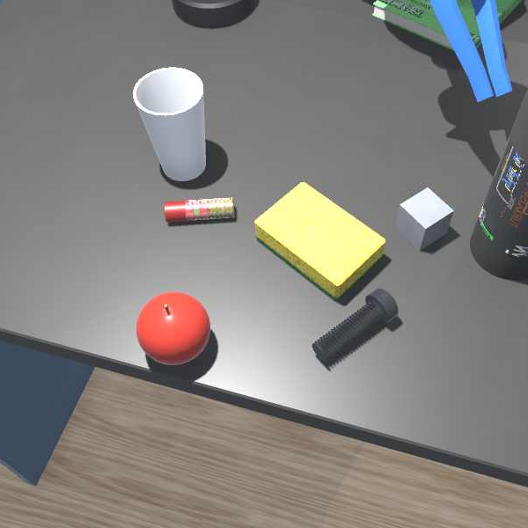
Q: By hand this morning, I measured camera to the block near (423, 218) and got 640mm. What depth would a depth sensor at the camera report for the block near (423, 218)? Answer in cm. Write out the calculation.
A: Depth = 64.0 cm (as stated)
There's nothing to calculate: the depth is 64.0 cm.
